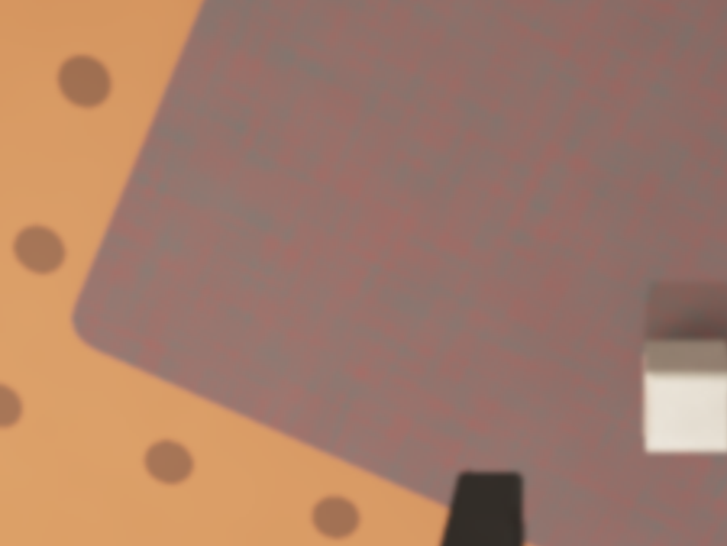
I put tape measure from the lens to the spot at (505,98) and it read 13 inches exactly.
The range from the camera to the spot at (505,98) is 13 inches.
